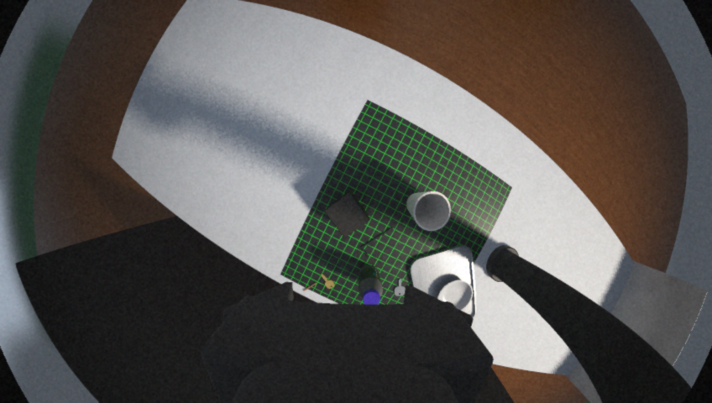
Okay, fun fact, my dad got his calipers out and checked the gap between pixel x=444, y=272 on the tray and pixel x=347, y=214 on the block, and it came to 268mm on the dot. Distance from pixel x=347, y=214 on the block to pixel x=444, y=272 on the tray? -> 268mm.
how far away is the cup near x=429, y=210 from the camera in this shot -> 458mm.
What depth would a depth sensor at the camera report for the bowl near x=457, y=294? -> 495mm.
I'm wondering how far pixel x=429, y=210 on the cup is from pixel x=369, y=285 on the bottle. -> 185mm.
